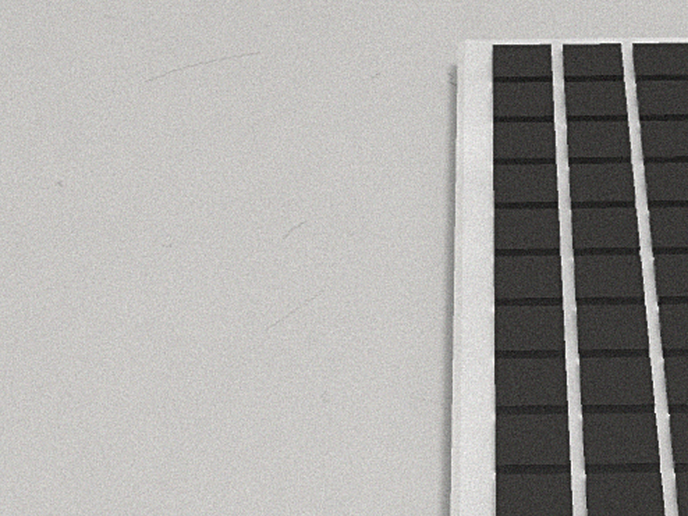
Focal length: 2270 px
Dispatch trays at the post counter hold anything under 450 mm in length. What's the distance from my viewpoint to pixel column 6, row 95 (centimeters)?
63.6
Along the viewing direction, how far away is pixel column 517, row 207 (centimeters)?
55.6
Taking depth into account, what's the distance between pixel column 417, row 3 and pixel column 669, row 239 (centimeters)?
15.5
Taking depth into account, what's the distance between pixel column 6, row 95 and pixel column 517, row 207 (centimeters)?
16.1
